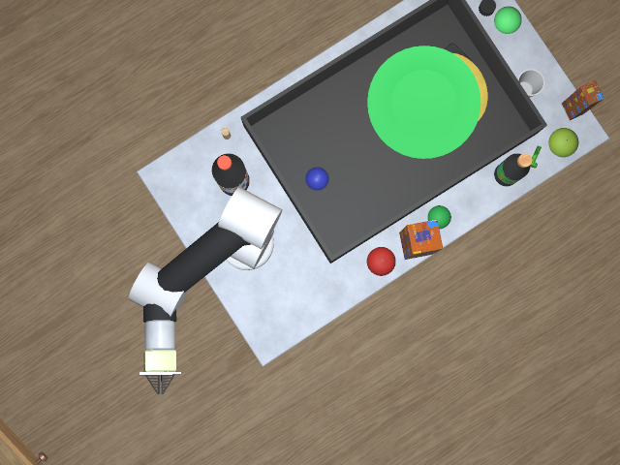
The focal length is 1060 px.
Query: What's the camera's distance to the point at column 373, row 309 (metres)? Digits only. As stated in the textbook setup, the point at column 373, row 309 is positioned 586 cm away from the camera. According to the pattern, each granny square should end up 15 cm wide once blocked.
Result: 5.86
